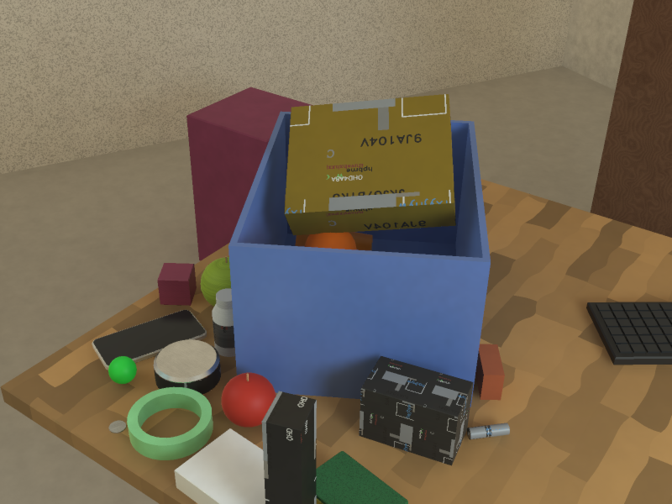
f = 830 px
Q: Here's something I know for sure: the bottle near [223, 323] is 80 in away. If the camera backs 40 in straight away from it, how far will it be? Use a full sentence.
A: That would be 120 in.
